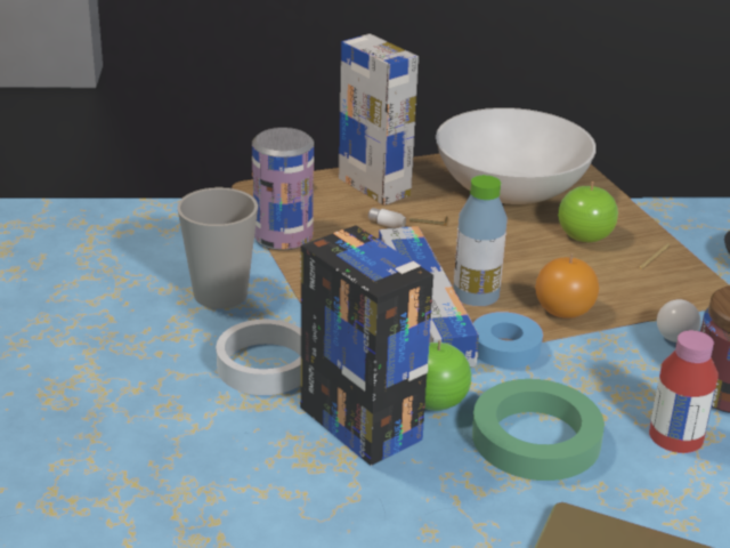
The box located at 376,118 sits 1447 mm from the camera.
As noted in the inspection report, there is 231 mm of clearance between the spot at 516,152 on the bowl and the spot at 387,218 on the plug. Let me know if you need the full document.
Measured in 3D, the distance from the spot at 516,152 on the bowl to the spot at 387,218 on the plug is 231 mm.
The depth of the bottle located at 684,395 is 1040 mm.
